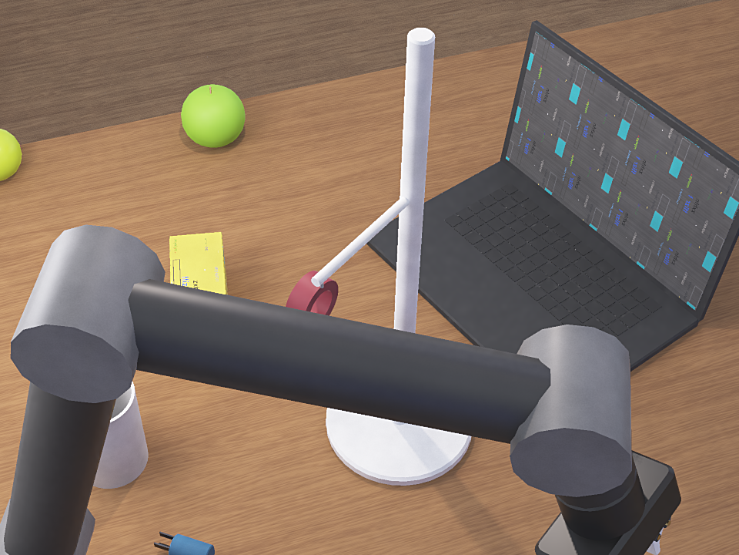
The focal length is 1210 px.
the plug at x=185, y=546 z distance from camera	1188 mm
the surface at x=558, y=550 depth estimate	893 mm
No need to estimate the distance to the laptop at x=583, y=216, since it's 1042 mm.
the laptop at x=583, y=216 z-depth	1042 mm
